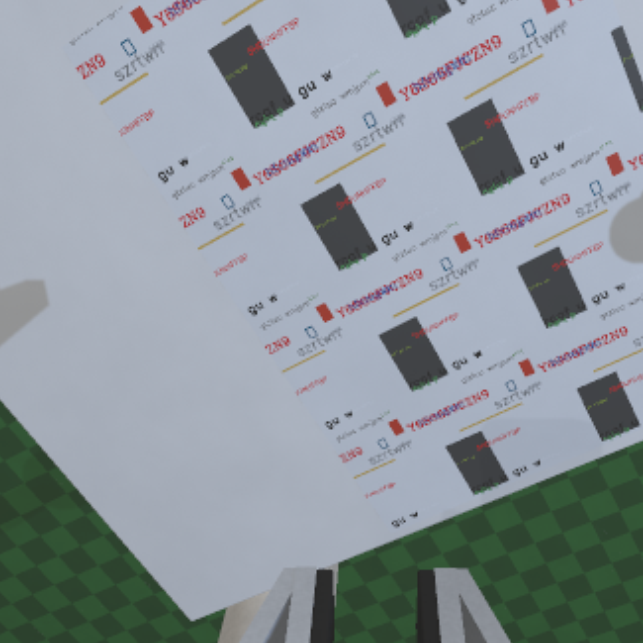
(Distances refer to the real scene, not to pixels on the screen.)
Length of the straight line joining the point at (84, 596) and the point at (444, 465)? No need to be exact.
141 cm.
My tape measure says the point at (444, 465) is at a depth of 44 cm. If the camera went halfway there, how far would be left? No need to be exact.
22 cm.
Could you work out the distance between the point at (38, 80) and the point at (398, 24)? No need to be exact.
16 cm.
